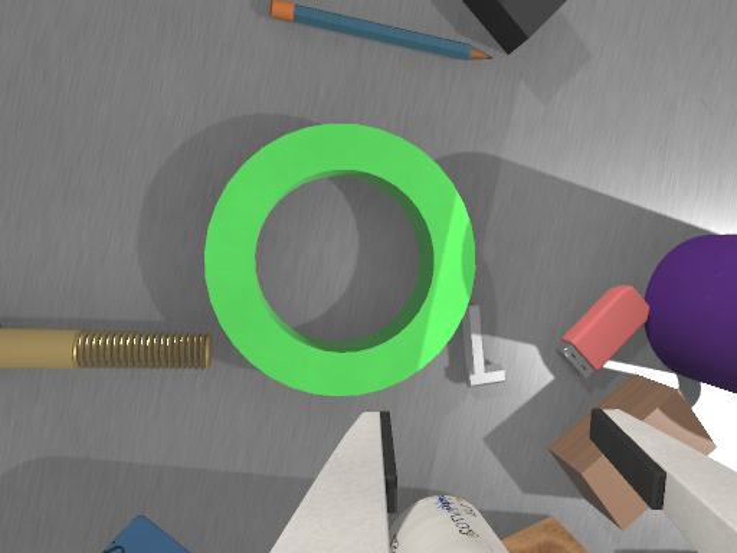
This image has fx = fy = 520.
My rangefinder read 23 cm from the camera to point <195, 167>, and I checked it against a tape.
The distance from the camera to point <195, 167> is 23 cm.
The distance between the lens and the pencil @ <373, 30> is 23.2 cm.
